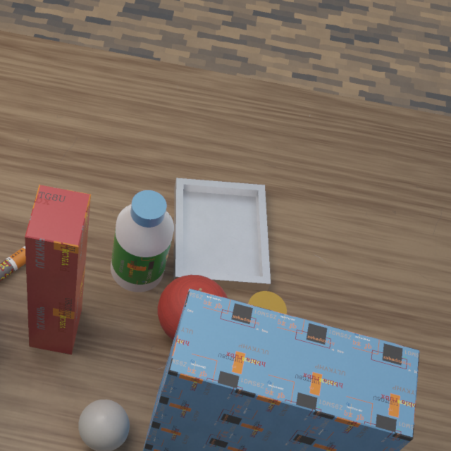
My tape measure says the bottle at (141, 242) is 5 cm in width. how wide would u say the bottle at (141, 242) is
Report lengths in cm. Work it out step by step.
True size = 5.0 cm (your figure)
No estimate is needed, so the answer is 5.0 cm.
